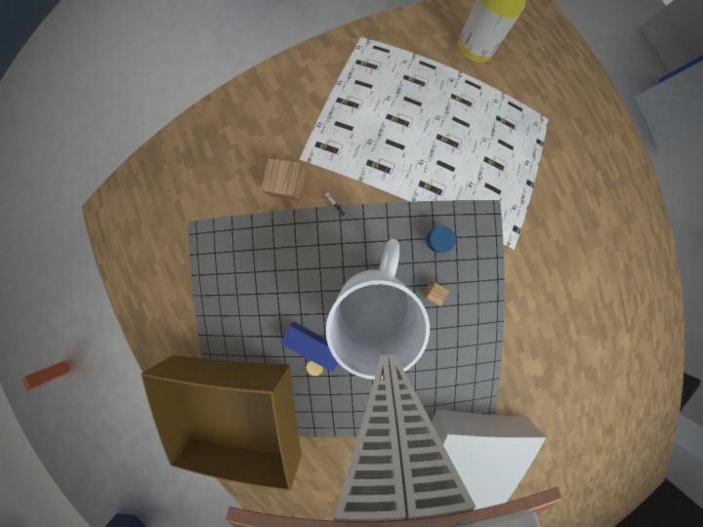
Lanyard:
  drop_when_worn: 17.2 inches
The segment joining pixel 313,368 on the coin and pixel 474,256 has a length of 9.7 inches.
